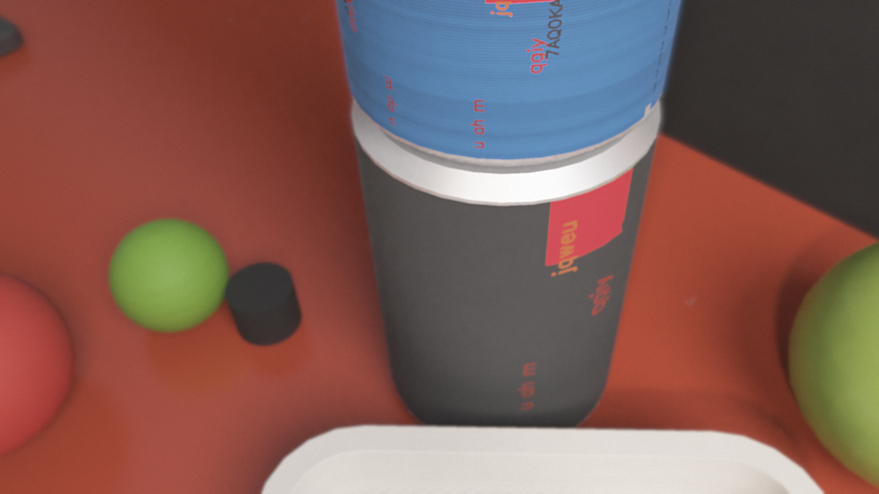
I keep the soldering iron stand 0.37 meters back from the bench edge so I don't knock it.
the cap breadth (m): 0.023
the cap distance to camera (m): 0.255
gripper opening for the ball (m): 0.037
